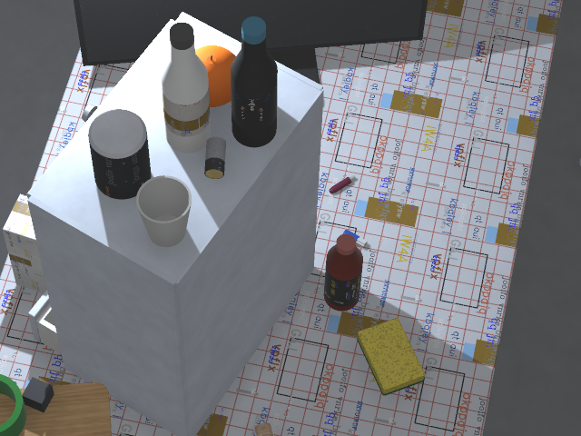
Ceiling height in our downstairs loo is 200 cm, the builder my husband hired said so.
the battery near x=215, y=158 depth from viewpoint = 233 cm
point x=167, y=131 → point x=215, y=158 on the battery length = 8 cm
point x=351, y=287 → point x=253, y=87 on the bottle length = 60 cm
